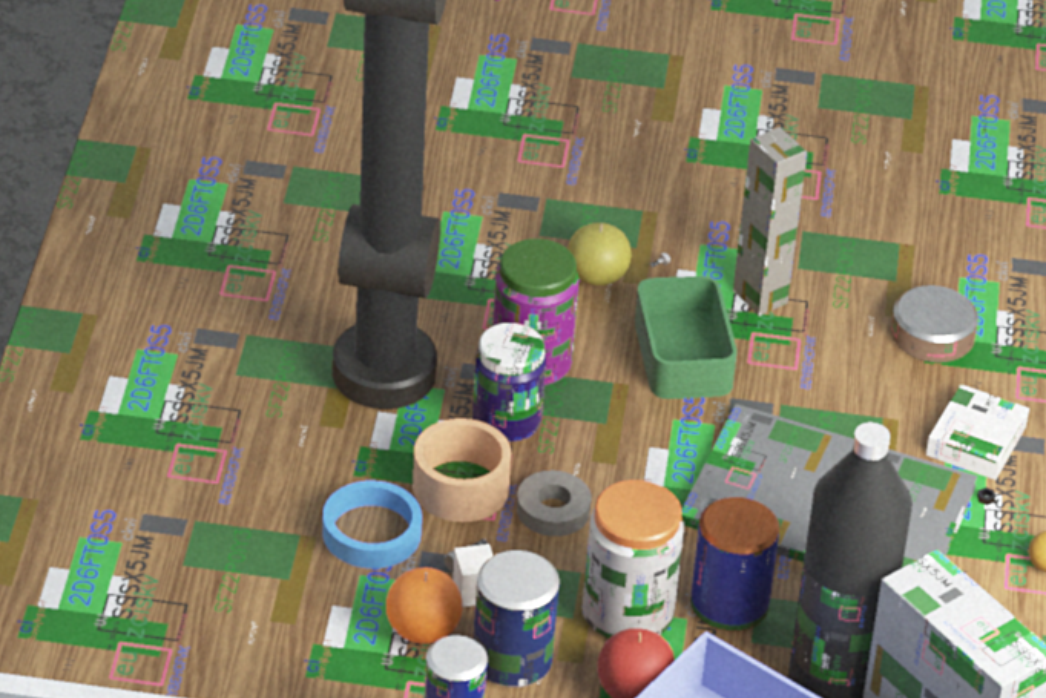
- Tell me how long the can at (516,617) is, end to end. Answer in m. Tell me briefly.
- It's about 0.13 m long.
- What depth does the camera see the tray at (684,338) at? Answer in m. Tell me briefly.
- That's 4.11 m.
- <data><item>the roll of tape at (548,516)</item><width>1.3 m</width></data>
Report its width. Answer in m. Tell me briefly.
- That 1.3 m doesn't fit this picture. I'd estimate 0.07 m.
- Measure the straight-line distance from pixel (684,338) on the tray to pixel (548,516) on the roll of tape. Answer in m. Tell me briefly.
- roughly 0.31 m
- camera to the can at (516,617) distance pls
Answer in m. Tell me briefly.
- The can at (516,617) sits about 3.67 m away.
